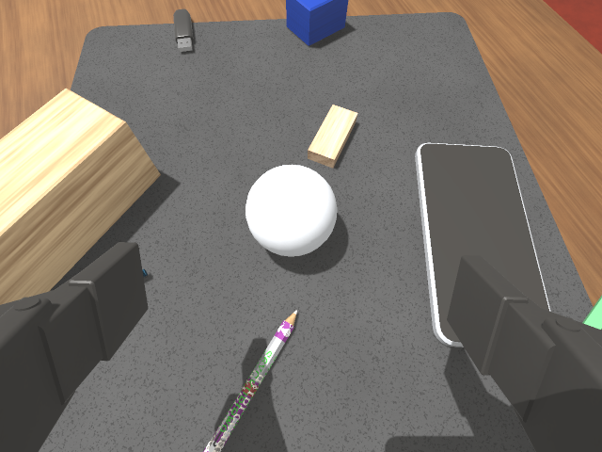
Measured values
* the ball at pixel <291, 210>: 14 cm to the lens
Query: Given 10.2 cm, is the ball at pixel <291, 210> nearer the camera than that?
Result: No
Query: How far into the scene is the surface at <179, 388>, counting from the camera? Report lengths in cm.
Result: It's 14.9 cm away.
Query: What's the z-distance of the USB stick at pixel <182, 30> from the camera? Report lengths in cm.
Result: 24 cm.
